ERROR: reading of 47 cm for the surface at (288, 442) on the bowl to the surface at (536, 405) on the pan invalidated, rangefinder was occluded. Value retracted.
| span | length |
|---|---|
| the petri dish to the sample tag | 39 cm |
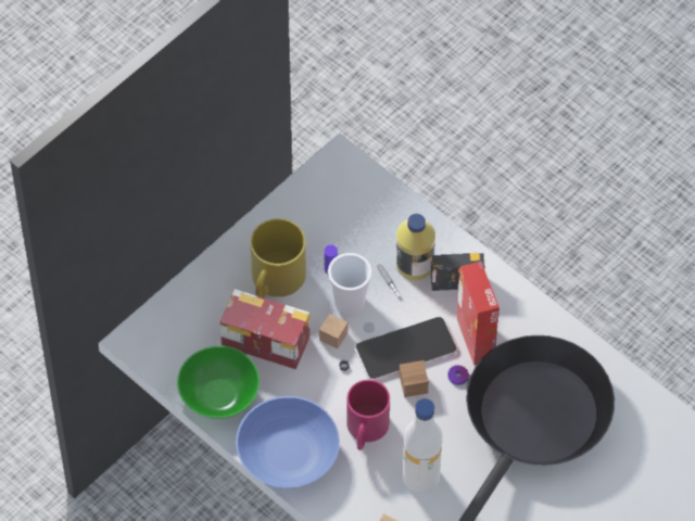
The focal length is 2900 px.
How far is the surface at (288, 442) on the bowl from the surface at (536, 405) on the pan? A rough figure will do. 41 cm
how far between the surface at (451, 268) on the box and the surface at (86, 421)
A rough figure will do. 85 cm
